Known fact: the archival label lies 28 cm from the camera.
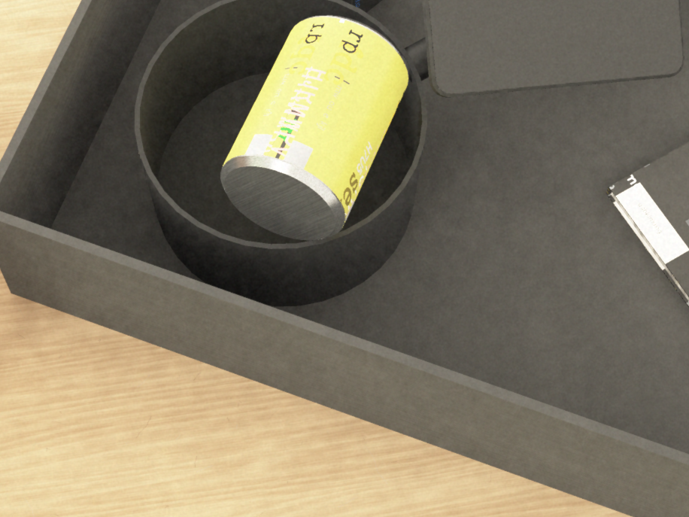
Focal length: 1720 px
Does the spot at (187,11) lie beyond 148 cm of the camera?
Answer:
No.
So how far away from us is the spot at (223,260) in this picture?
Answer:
100 cm.
